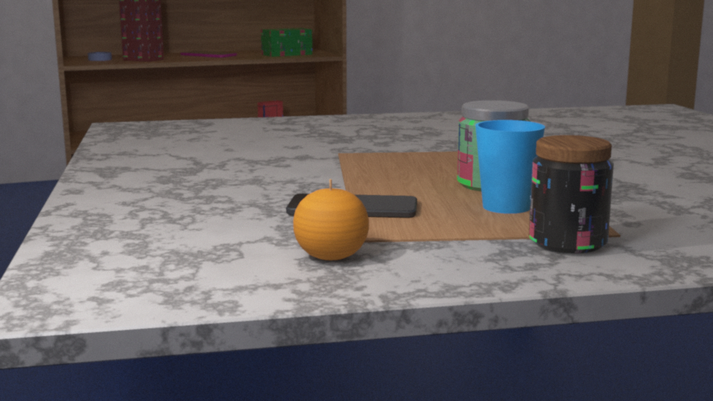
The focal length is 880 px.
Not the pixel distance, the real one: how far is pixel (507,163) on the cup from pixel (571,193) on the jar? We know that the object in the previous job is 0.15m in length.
0.144m
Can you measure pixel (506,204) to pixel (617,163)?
0.336m
